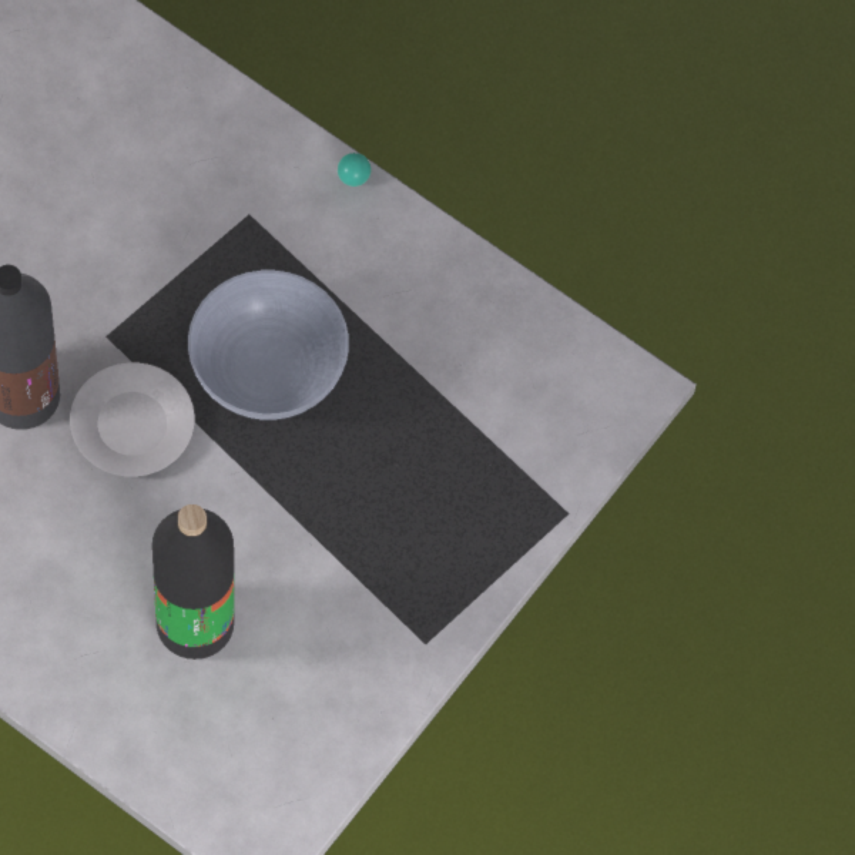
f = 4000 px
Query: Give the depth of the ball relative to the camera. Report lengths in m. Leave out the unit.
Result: 4.68
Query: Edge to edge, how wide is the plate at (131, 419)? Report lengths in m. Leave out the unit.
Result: 0.14
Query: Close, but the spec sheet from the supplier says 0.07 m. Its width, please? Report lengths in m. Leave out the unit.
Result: 0.07
